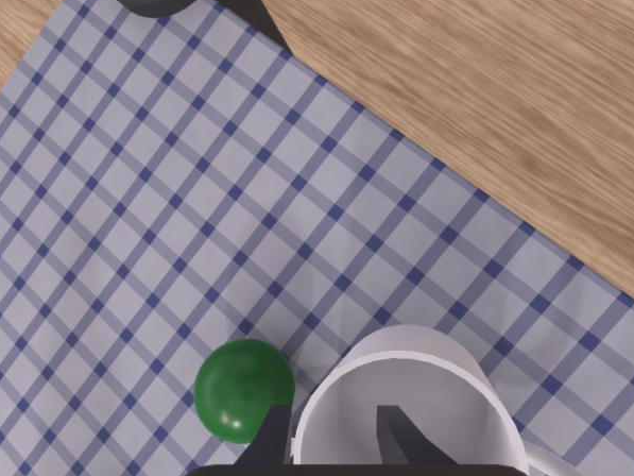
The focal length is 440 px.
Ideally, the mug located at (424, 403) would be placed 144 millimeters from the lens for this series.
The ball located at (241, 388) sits 222 millimeters from the camera.
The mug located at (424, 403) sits 249 millimeters from the camera.
